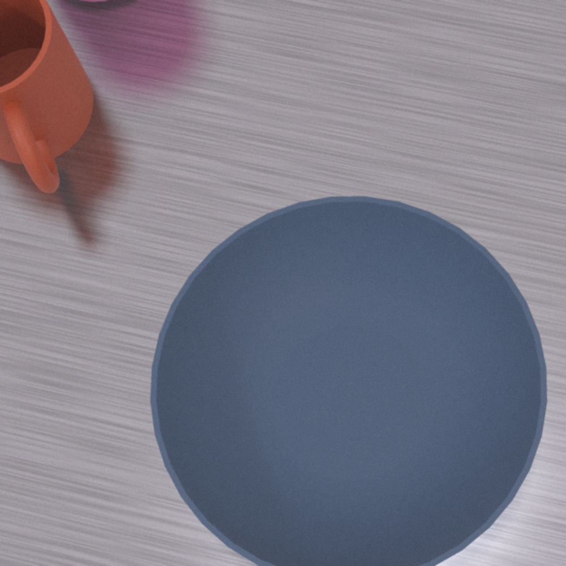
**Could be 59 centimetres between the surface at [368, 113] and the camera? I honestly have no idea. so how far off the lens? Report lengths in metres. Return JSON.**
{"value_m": 0.837}

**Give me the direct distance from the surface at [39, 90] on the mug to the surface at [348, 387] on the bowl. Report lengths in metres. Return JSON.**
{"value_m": 0.217}

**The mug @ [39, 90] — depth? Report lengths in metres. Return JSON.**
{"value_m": 0.775}

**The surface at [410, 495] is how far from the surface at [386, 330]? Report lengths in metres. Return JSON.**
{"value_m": 0.087}

